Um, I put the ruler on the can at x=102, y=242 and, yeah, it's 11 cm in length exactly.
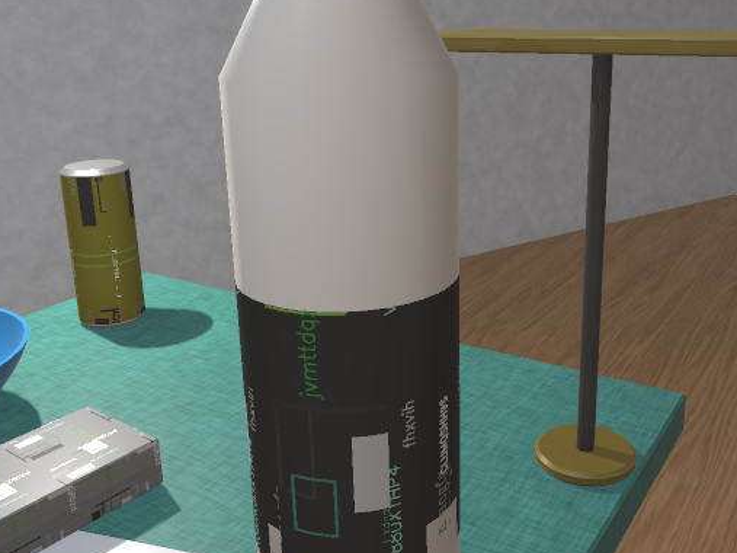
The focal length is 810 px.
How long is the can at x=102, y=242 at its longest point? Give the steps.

Actual size = 11.0 cm (from the question)
So the length is 11.0 cm.
